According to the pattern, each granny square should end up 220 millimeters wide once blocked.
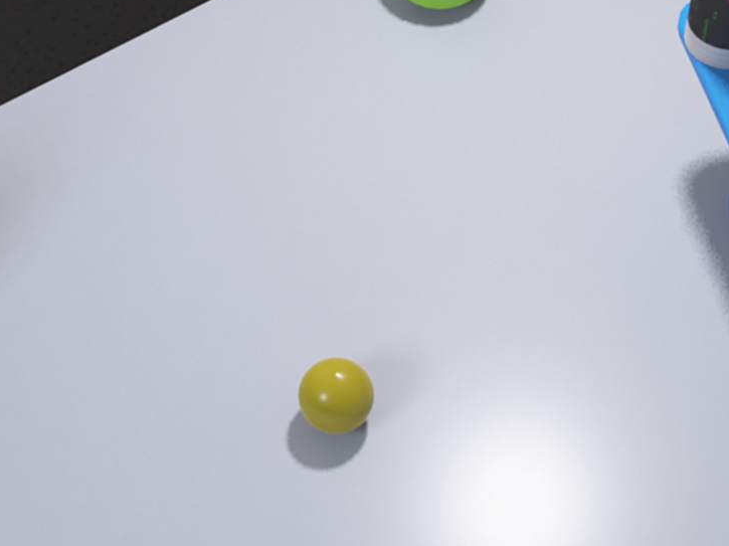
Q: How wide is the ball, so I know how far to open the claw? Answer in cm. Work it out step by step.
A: Depth ≈ 95.6 cm
Edges: (298, 395), (373, 395)
Size in pixels = 373 - 298 = 75 px
Focal length ≈ 1730 px
True size = depth · size in pixels / focal length = 95.6 · 75 / 1730 = 4.1 cm
